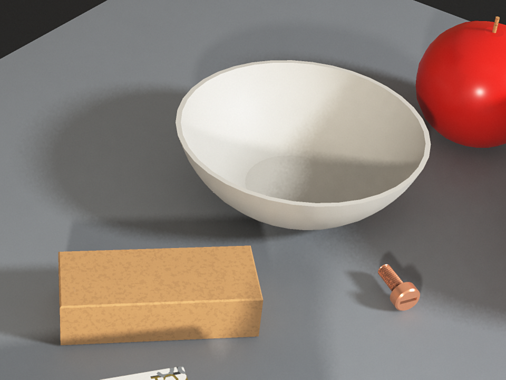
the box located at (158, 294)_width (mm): 48
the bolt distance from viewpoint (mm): 611
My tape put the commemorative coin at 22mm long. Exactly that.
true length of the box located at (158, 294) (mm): 101
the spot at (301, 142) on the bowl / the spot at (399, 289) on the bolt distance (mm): 148
